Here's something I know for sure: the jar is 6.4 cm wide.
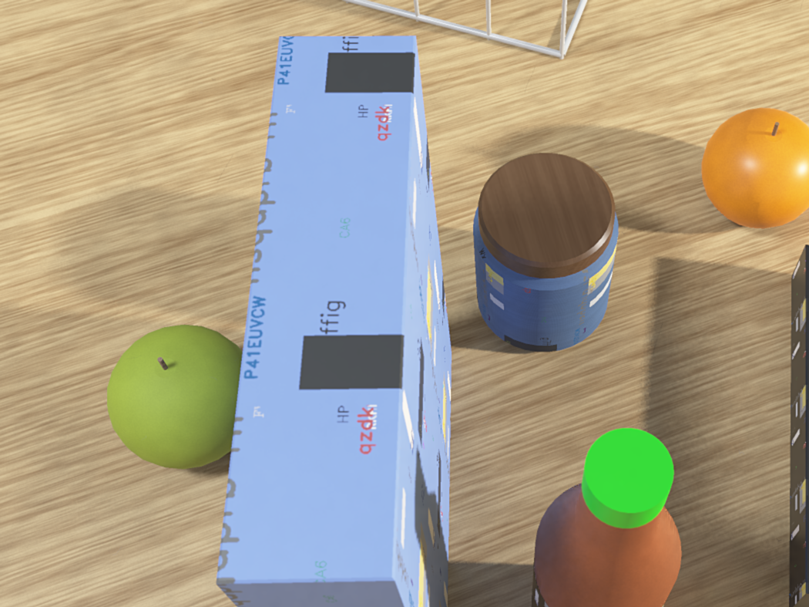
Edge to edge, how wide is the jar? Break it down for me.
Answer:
Physical size = 6.4 cm (as stated)
Answer: 6.4 cm
